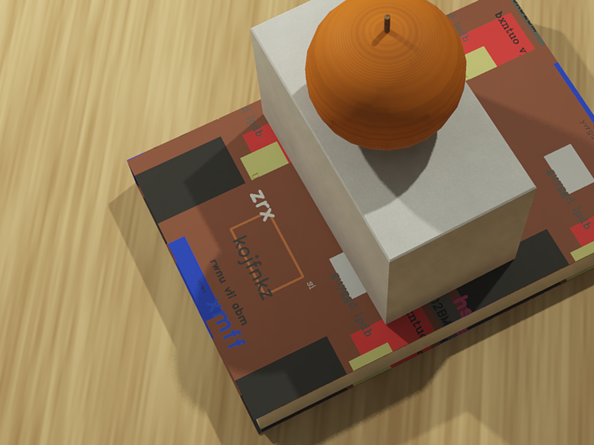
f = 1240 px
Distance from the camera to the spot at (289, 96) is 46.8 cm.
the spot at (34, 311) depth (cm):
53.5
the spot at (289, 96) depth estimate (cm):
46.8
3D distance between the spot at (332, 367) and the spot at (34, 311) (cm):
13.6
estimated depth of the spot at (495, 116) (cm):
53.5
